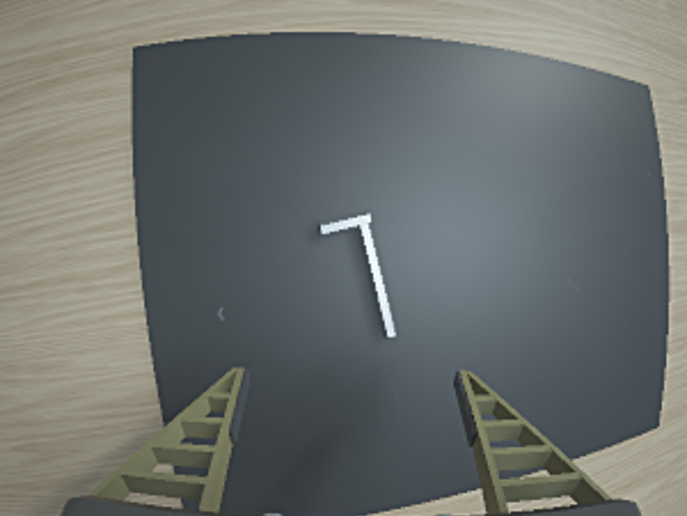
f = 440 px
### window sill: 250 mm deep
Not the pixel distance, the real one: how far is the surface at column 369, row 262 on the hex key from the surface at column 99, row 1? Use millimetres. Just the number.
167

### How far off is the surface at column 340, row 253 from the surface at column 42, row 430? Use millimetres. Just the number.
148

